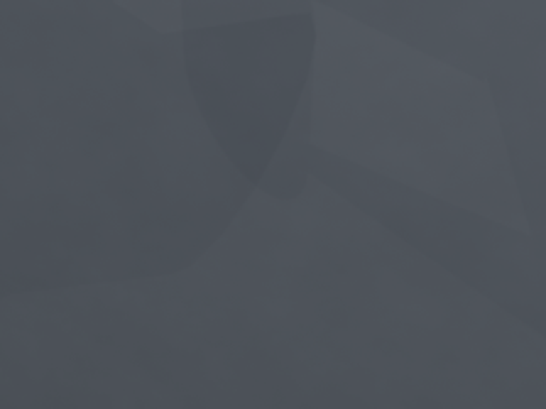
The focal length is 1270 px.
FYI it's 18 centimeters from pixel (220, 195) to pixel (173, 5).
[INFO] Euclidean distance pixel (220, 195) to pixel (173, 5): 18 centimeters
